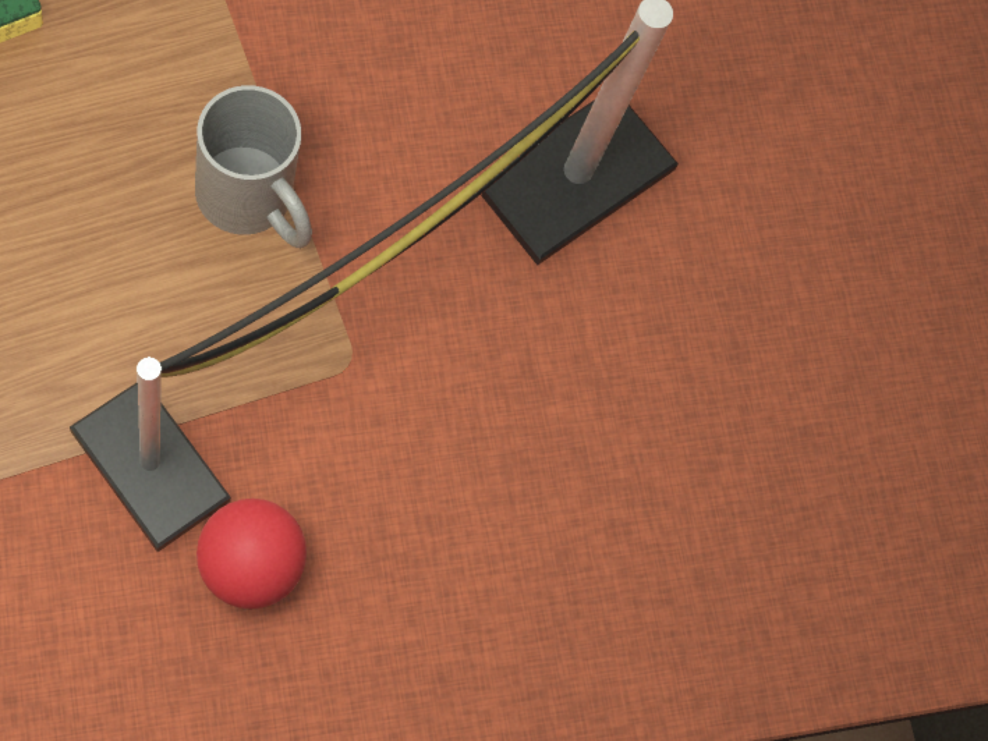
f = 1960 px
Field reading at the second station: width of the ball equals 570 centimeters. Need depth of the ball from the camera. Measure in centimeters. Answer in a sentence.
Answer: It's 116.3 centimeters away.
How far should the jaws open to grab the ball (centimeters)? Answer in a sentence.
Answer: I think there's been a mix-up: it looks like 6.5 centimeters, not 570 centimeters.
